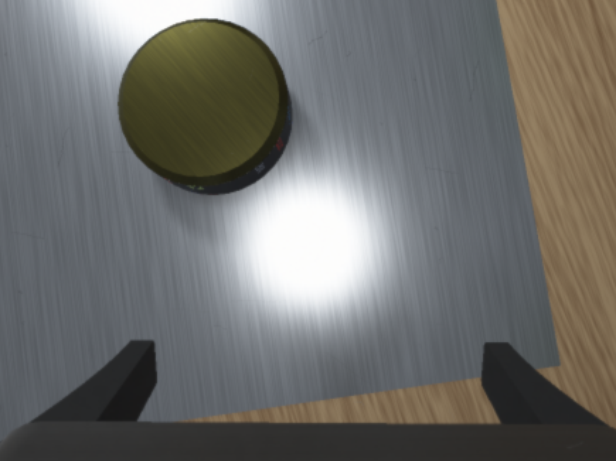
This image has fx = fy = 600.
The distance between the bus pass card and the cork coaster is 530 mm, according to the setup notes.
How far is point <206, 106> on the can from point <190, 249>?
78 mm.
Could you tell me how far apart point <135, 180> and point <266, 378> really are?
129 mm.
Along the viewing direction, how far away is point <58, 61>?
338 mm.
